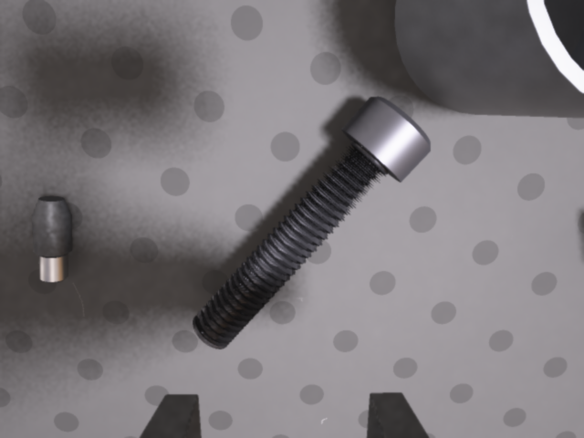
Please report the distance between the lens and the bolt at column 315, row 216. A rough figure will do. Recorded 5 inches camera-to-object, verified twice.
5 inches
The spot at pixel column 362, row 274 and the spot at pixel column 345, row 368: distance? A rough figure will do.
2 inches
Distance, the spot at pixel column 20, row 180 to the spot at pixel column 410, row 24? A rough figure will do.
6 inches
